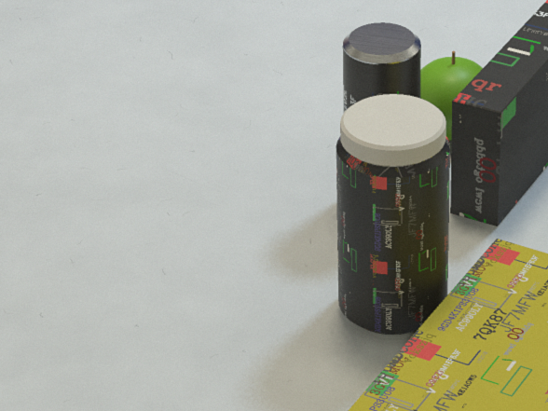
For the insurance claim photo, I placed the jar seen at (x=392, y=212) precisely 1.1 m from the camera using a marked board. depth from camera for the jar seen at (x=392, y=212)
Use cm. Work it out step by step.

Distance ~ 110.0 cm (as stated)
There's nothing to calculate: the depth is 110.0 cm.
